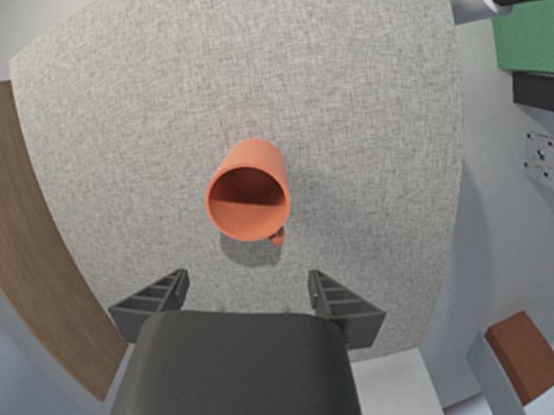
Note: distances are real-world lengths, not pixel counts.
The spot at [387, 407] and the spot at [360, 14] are 0.711 m apart.
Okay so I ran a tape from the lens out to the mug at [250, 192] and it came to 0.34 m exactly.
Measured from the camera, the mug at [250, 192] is 0.34 m away.
